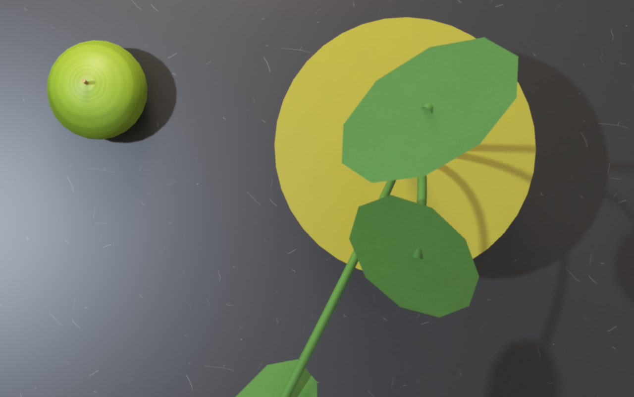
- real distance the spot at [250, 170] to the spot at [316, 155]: 142mm
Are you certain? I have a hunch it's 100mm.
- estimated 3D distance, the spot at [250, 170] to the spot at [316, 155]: 142mm
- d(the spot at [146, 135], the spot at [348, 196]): 199mm
